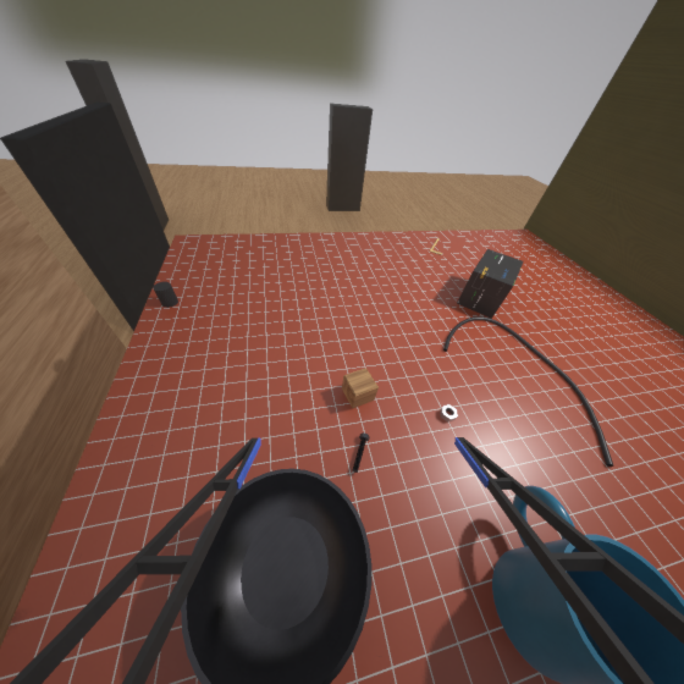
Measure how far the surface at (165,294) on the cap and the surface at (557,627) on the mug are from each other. Looks like 0.495 metres.
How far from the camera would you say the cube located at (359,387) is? Its depth is about 0.293 metres.
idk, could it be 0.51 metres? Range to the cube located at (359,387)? Looks like 0.293 metres.
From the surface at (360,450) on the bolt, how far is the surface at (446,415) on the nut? 0.107 metres or so.
